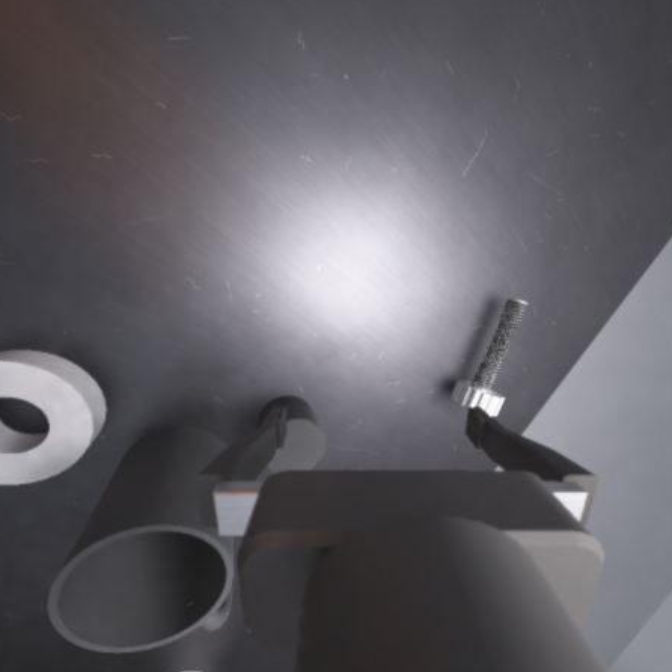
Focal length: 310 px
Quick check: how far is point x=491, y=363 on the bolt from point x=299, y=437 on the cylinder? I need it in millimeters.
160
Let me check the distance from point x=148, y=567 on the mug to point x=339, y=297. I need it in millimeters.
197
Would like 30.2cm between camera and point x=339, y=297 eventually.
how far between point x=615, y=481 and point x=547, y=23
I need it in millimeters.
2542
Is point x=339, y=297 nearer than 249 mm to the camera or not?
yes
